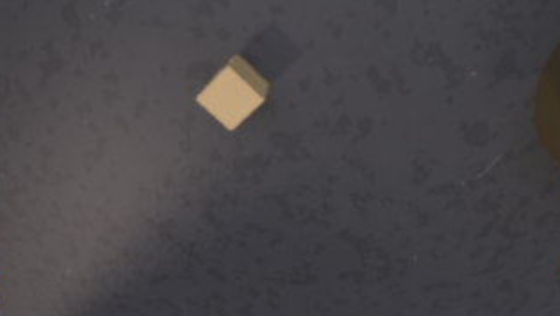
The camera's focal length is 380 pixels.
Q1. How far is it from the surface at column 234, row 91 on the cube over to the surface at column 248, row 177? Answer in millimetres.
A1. 58 millimetres

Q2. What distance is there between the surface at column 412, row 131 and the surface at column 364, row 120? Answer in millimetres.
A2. 25 millimetres

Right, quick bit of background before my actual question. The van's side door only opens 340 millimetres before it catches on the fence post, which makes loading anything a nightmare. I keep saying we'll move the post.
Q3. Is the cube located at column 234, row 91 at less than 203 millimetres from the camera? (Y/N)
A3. Y

